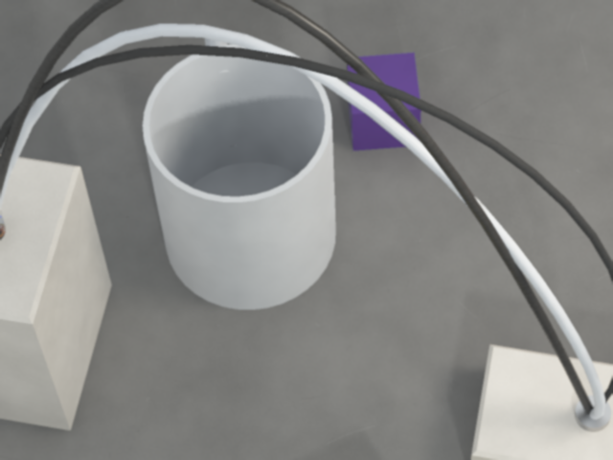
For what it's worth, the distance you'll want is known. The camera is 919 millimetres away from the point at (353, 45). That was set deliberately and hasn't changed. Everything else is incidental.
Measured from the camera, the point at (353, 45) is 919 millimetres away.
